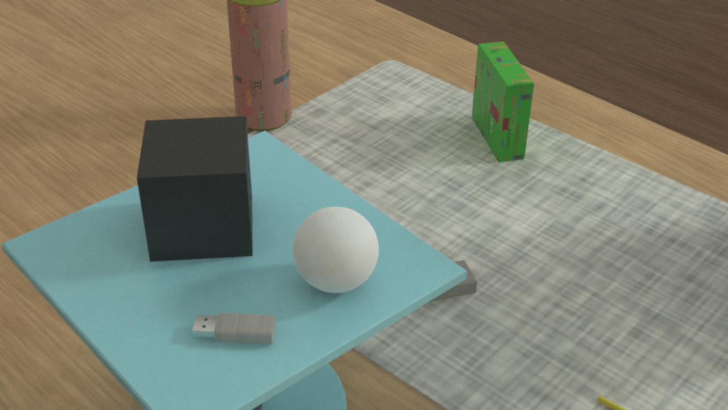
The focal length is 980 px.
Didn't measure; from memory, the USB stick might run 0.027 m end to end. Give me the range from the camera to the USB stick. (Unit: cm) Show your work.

Physical span ≈ 4.3 cm
Edge pixels: (193, 325), (275, 329)
Apparent span = √((275 - 193)² + (329 - 325)²) = 82 px
Depth = focal length · physical span / apparent span = 980 · 4.3 / 82 = 51.4 cm
